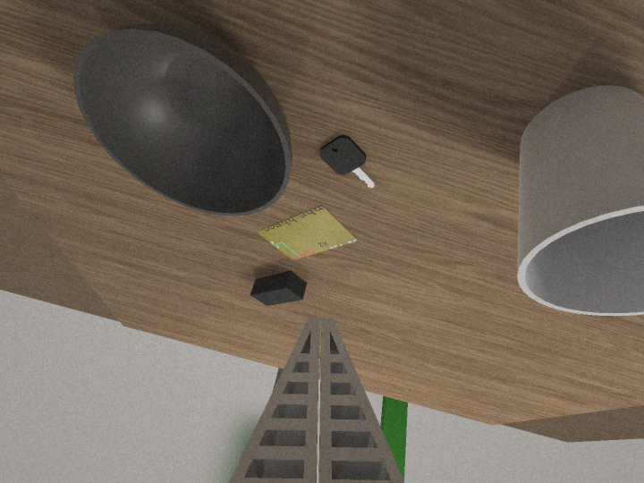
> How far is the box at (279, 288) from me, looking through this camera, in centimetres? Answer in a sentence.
The box at (279, 288) has a depth from the camera of 37.6 centimeters.
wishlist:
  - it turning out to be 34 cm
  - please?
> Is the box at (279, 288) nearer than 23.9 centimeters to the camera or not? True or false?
false
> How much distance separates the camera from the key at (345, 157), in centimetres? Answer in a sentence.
Relative to the camera, the key at (345, 157) sits at a depth of 23.4 centimeters.
